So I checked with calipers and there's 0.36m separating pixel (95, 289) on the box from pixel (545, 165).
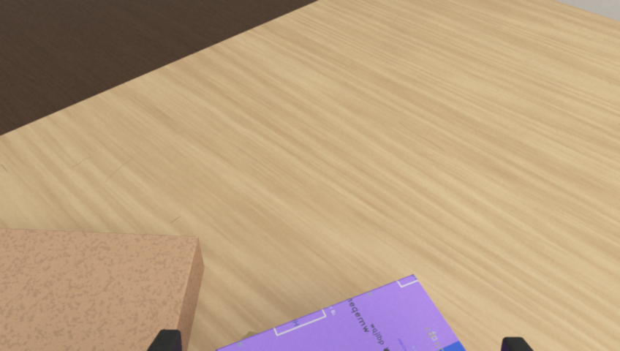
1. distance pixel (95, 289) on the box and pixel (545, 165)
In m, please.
0.36m.
